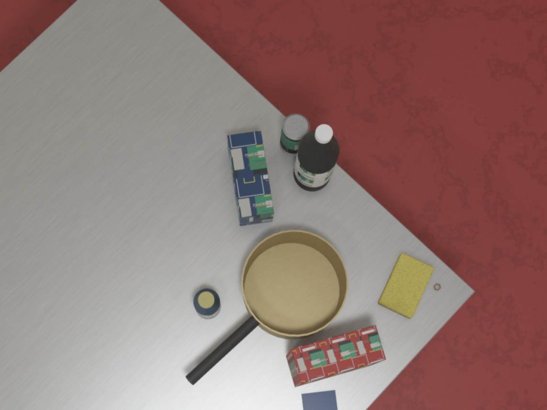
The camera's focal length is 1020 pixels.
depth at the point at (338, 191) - 2.07 metres.
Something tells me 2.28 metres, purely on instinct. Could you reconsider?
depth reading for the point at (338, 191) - 2.07 metres.
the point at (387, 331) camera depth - 2.01 metres.
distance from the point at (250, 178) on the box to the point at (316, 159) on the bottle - 0.17 metres.
